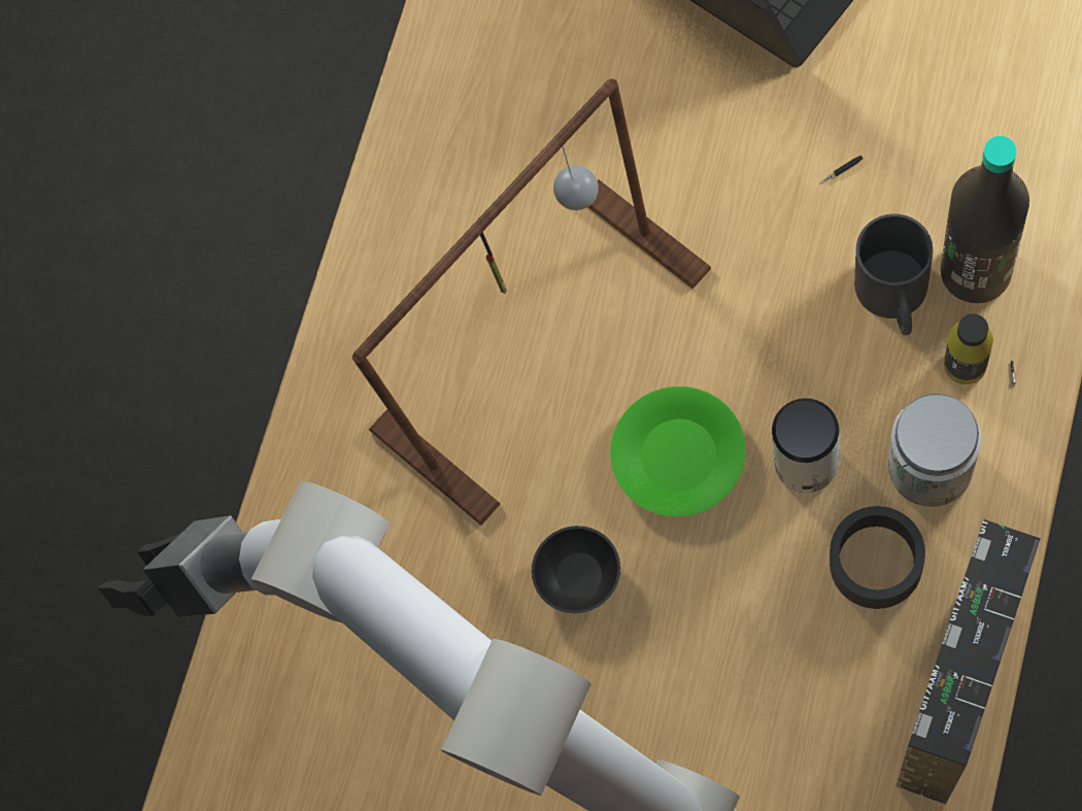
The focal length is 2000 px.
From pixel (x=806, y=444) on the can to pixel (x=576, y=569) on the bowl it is 0.28 metres.
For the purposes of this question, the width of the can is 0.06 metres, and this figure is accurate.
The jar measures 0.08 metres across.
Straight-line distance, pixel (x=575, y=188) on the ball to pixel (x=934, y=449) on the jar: 0.41 metres.
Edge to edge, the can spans 0.06 metres.
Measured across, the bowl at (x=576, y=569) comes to 0.08 metres.
